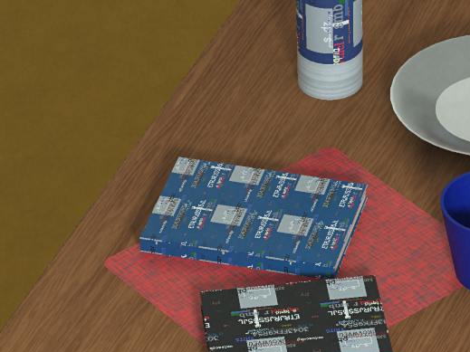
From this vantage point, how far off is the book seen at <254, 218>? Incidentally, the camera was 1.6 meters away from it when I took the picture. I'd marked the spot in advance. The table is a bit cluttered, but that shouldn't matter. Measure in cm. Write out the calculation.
Depth = 160.0 cm, as given
So the depth is 160.0 cm.
